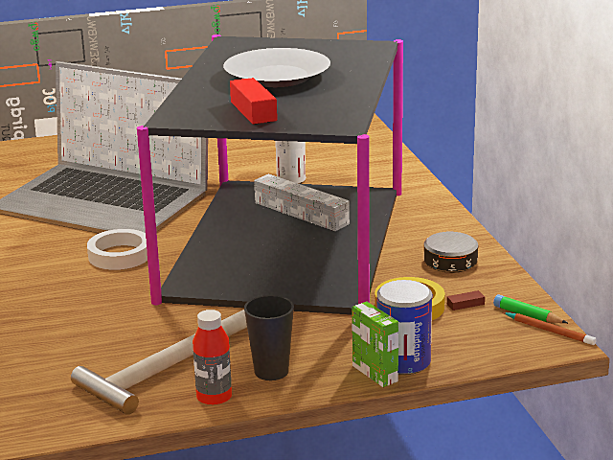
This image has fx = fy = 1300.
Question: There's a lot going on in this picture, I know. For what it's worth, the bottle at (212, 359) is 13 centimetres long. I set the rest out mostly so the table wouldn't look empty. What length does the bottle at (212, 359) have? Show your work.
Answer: Real size = 13.0 cm (your figure)
Answer: 13.0 cm
